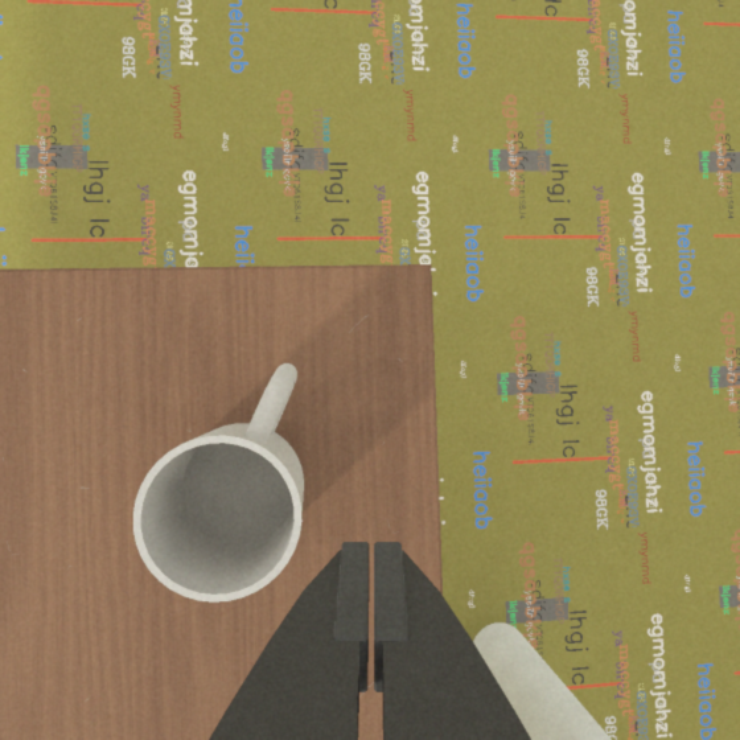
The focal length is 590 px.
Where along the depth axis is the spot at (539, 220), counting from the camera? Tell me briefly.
38.4 inches from the camera.
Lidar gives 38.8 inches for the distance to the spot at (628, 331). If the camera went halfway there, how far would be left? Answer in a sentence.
That would be 19.4 inches.
